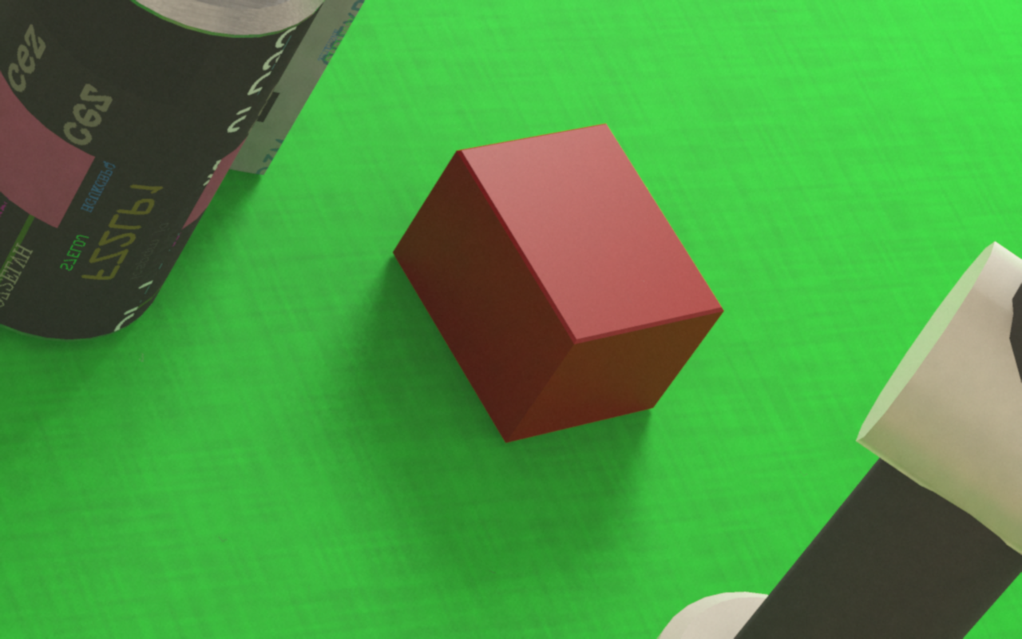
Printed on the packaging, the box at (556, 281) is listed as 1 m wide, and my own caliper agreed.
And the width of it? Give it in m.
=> About 0.064 m, going by the photo. Is 1 m a typo?
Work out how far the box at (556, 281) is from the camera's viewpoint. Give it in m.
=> 1.016 m.
